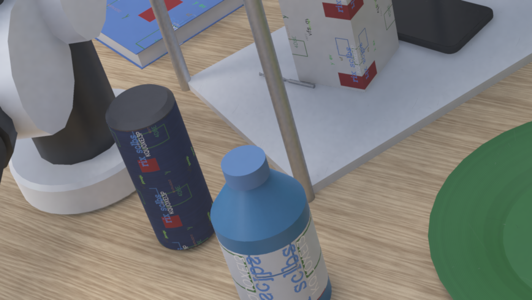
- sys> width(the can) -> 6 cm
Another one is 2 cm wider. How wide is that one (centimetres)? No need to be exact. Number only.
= 8
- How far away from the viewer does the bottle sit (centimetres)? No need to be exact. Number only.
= 72
